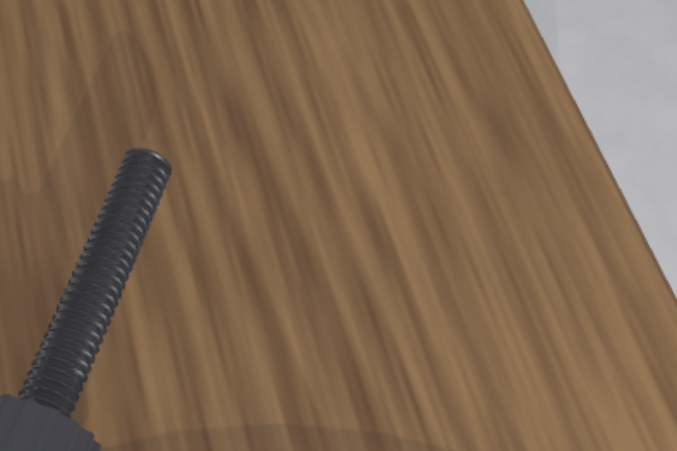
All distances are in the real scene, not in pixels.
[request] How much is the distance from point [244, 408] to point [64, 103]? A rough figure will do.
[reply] It comes to 10 cm.
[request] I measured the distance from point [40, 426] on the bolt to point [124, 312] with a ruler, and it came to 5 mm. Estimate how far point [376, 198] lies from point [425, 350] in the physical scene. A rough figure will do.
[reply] Just about 4 cm.
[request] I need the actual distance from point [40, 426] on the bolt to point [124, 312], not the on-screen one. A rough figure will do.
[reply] I think there's been a mix-up: it looks like 5 cm, not 5 mm.
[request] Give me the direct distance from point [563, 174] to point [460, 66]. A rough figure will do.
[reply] About 4 cm, straight-line.
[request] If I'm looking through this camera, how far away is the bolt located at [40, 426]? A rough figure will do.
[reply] 25 cm, roughly.
